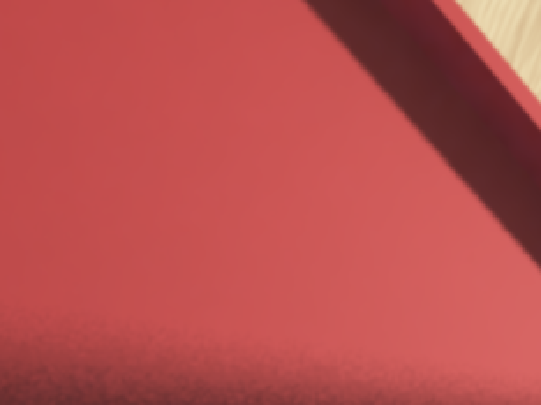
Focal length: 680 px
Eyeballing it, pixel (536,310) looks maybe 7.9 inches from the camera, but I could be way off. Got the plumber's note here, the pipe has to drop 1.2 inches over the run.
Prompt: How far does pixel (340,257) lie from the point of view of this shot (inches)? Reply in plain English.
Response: Its depth is about 7.7 inches.

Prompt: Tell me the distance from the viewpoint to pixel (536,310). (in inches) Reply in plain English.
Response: It's 8.2 inches away.

